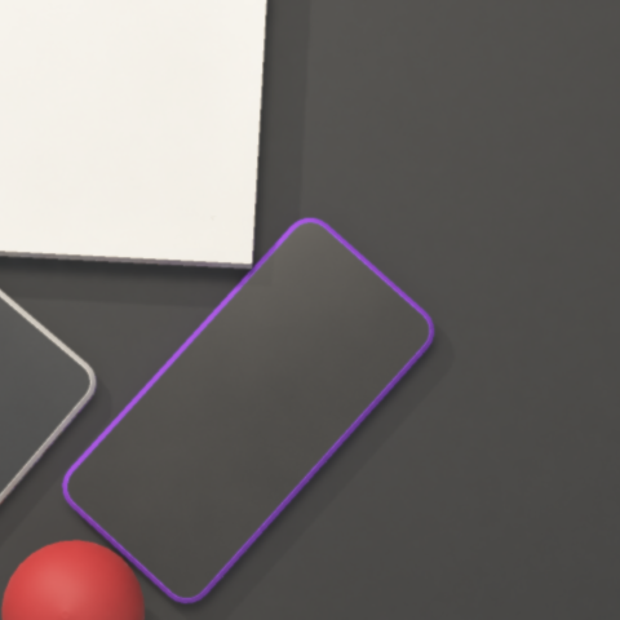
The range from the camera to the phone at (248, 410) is 31in.
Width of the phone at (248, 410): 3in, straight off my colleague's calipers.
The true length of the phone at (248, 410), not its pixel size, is 6.2in.
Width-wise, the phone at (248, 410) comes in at 3in.
